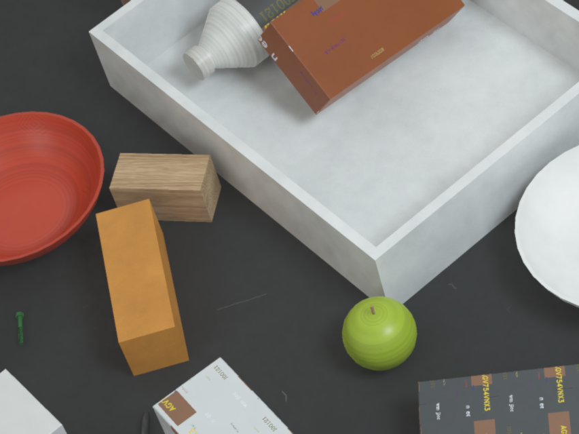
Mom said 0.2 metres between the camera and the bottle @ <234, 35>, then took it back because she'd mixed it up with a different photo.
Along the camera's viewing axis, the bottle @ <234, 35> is 1.9 metres out.
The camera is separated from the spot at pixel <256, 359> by 1.7 metres.
